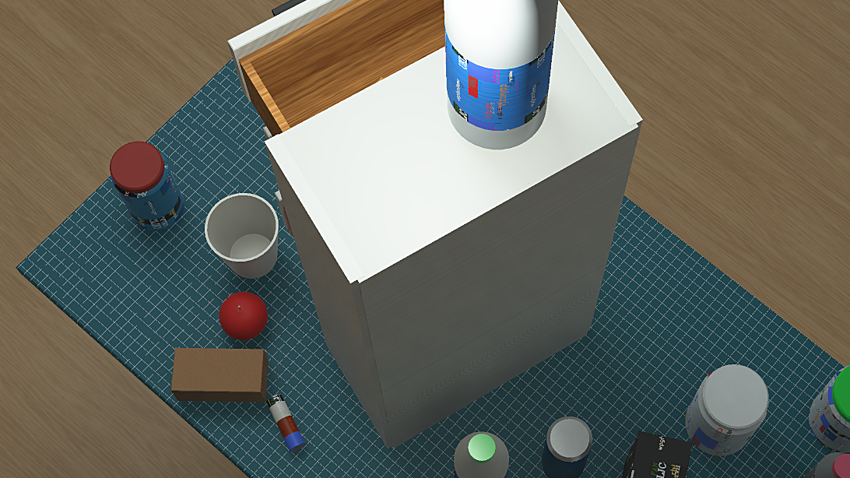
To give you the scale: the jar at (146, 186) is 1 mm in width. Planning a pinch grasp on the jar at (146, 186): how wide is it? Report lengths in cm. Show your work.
1 mm can't be right, so I'll go by the picture.
Distance: about 185.9 cm
Opposite edges: (121, 198), (171, 173)
Size in the image = sqrt((171 - 121)^2 + (198 - 173)^2) = 56 px
Focal length: about 1520 px
Physical size = distance * size in the image / focal length = 185.9 * 56 / 1520 = 6.8 cm
